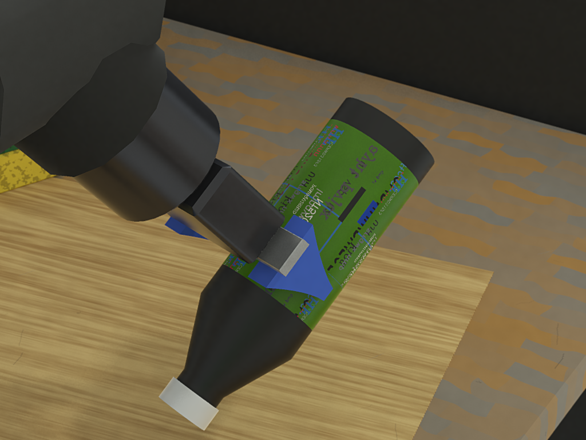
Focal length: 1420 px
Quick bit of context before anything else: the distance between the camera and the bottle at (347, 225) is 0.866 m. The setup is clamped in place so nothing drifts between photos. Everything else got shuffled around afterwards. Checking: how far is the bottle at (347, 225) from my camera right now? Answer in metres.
0.866 m.

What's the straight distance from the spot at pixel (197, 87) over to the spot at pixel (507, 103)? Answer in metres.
0.304 m.

